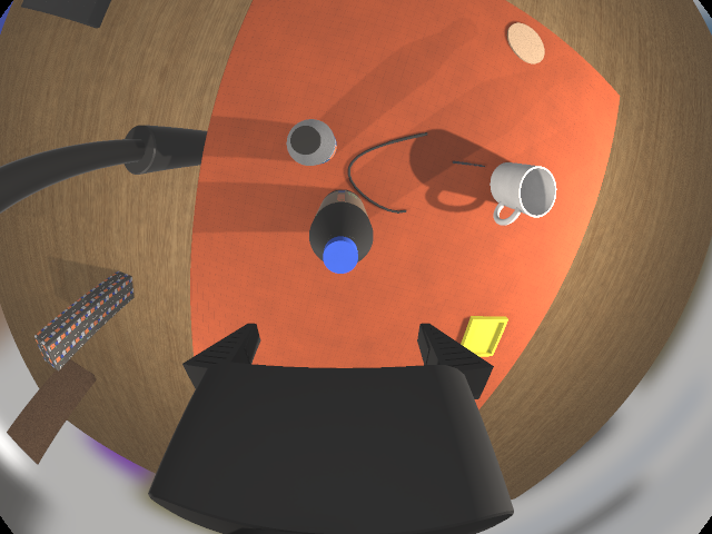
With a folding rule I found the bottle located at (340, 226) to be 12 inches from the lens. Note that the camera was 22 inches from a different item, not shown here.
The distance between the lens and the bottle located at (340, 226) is 12 inches.
